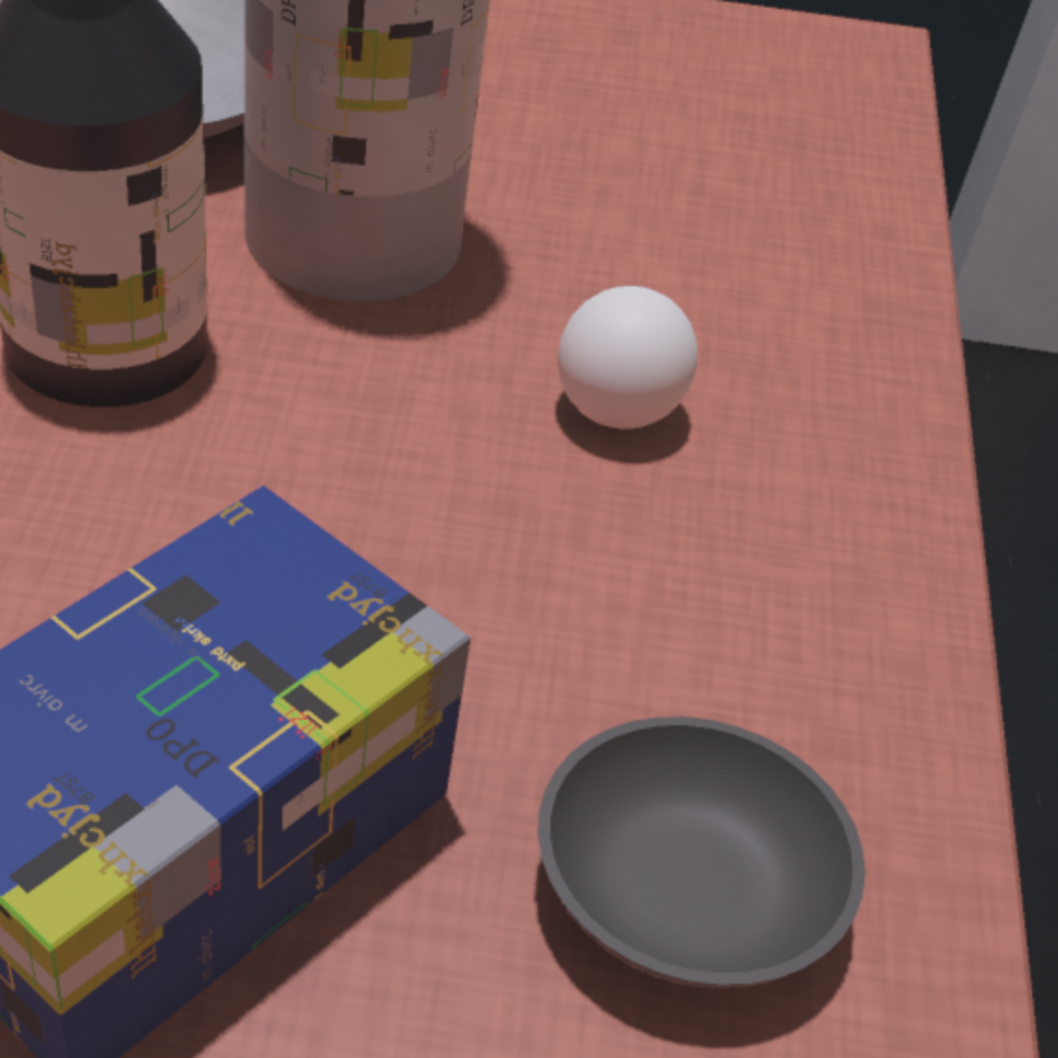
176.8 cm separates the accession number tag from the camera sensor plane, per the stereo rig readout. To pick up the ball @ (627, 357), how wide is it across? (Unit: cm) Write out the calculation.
Distance ≈ 50.6 cm
Edges: (558, 357), (696, 357)
Size in pixels = 696 - 558 = 138 px
Focal length ≈ 1670 px
Physical size = distance * size in pixels / focal length = 50.6 * 138 / 1670 = 4.2 cm
